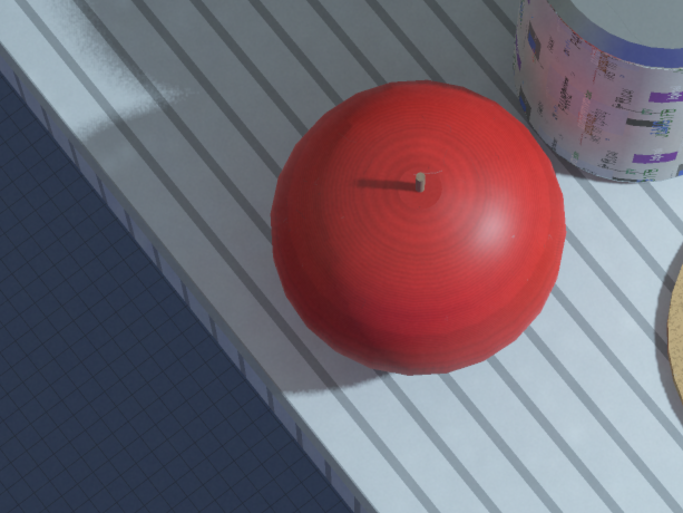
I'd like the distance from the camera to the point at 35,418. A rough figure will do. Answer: roughly 172 centimeters
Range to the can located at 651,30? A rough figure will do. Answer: roughly 81 centimeters
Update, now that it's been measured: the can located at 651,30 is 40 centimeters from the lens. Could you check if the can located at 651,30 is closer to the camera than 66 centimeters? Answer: yes
